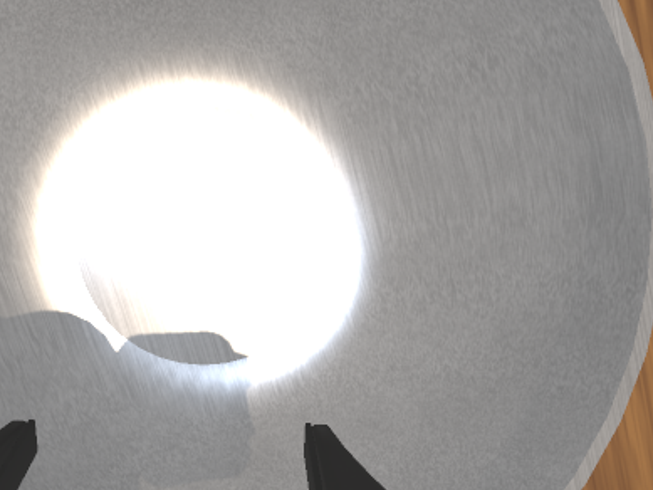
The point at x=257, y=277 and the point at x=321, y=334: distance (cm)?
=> Close to 2.1 centimeters.
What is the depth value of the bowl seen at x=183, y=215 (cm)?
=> It's roughly 14 centimeters from the lens.
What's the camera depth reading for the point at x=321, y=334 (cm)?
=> About 15.2 centimeters.
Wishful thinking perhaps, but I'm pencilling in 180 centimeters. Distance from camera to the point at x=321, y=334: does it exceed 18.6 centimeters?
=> No.
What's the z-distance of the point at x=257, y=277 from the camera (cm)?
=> The point at x=257, y=277 sits about 14.6 centimeters away.
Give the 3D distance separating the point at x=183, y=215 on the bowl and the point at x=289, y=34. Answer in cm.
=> Close to 4.4 centimeters.
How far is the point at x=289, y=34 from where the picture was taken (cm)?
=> 13.7 centimeters or so.
